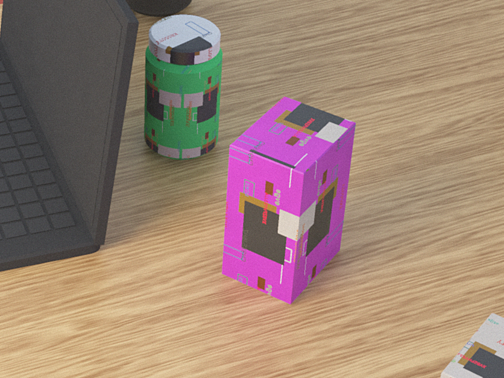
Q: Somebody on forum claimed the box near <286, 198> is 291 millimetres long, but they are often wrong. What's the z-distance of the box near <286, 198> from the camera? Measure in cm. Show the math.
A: Physical size ≈ 14.2 cm
Edges: (272, 296), (297, 101)
Size in the image = √((297 - 272)² + (296 - 101)²) = 197 px
Focal length ≈ 1380 px
Distance = focal length × physical size / size in the image = 1380 × 14.2 / 197 = 99.5 cm
